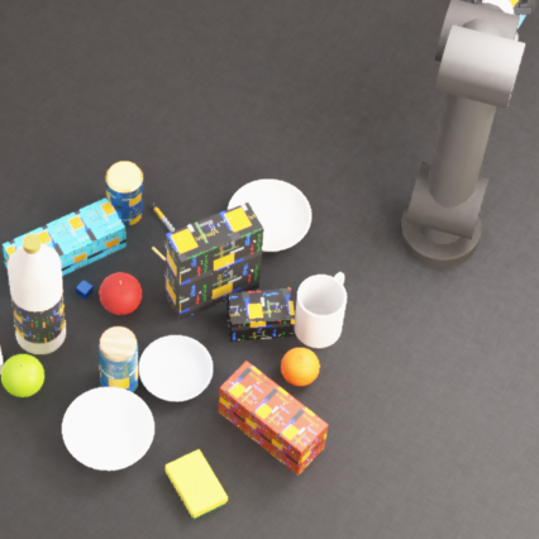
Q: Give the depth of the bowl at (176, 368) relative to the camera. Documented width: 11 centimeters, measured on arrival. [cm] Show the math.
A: True size ~ 11.0 cm (your figure)
Endpoints: (151, 344), (199, 391)
Apparent size = sqrt((199 - 151)**2 + (391 - 344)**2) = 67 px
Focal length ~ 2020 px
Distance from the camera = focal length * true size / apparent size = 2020 * 11.0 / 67 = 331.6 cm
